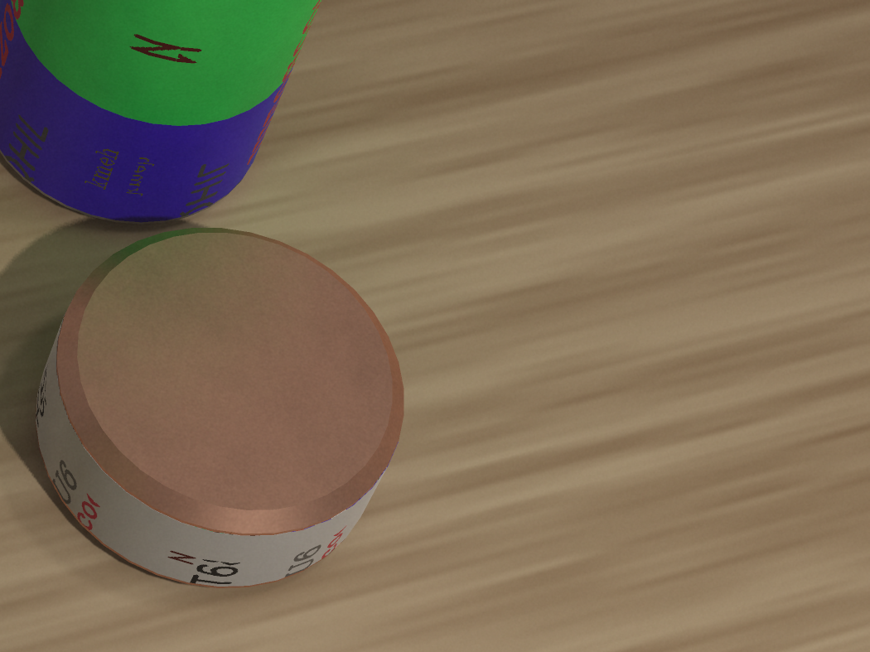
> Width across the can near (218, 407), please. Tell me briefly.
8.4 centimeters wide.
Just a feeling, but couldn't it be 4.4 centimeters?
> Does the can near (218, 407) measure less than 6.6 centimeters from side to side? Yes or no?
no
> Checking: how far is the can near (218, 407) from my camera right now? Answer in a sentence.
The camera is 90.8 centimeters from the can near (218, 407).
